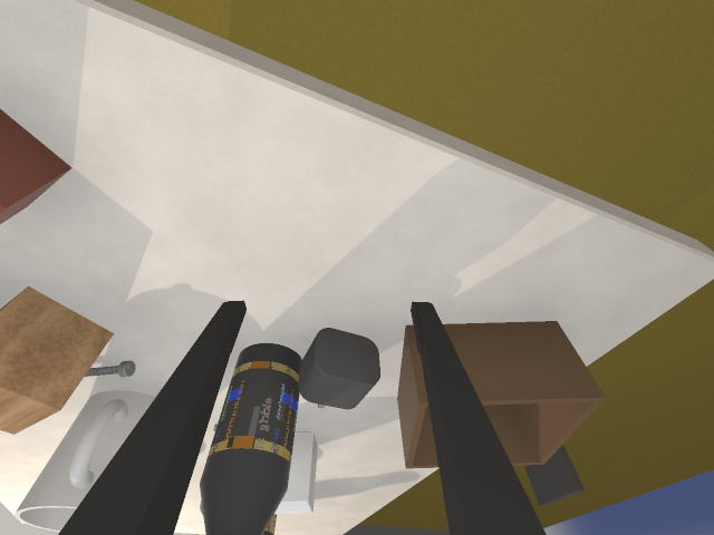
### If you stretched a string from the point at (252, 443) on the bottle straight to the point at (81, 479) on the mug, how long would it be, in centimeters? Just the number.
12.8

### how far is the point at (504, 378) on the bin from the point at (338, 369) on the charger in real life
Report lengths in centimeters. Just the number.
9.9

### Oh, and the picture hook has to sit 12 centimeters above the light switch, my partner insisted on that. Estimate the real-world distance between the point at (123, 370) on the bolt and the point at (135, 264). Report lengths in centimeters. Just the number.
10

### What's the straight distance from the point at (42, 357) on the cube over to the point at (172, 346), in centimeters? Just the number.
6.7

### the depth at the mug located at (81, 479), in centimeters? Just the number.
20.9

